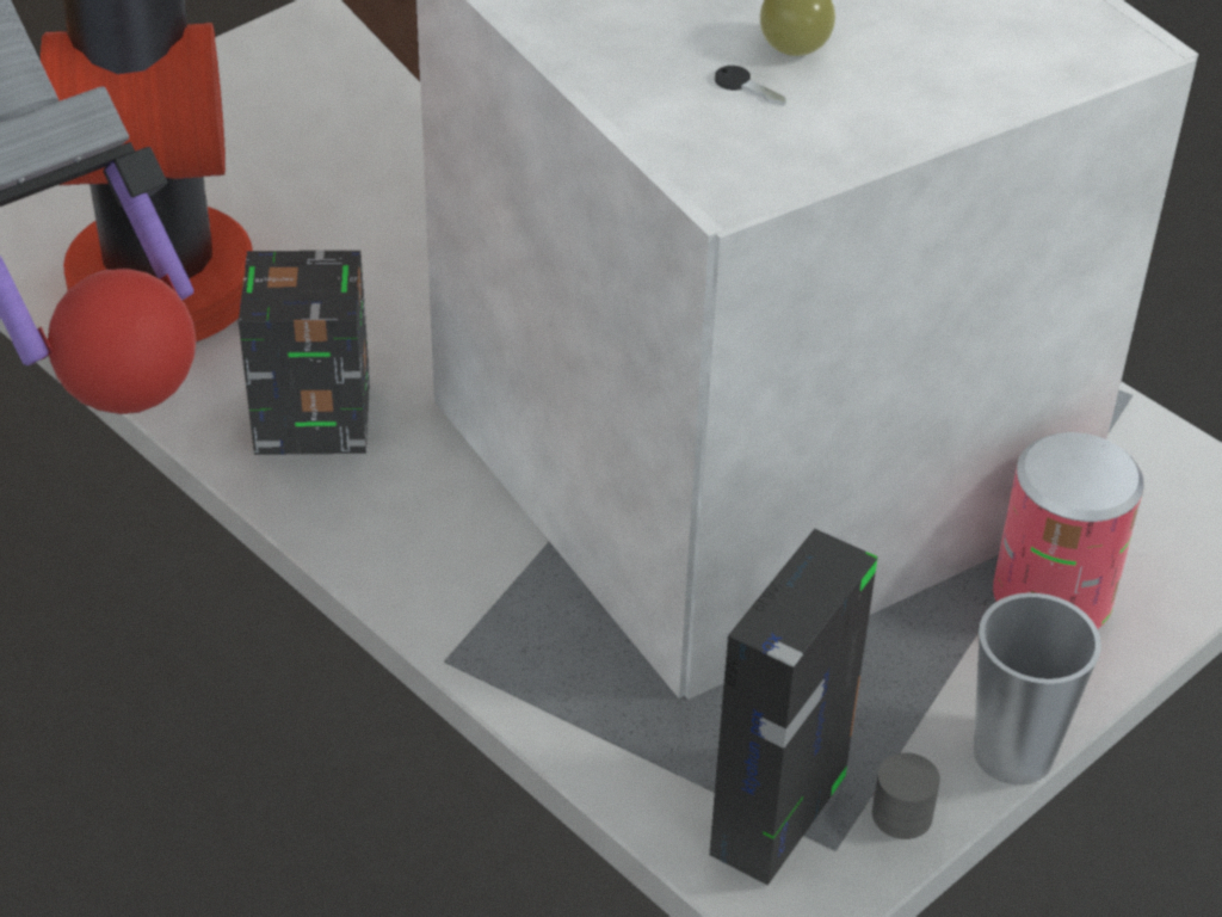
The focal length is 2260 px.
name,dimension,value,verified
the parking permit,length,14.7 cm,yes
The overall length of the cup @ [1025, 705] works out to 11.1 cm.
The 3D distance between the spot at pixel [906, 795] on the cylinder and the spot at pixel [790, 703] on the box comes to 14.6 cm.
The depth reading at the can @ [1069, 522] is 130.1 cm.
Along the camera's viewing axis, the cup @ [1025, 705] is 123.5 cm out.
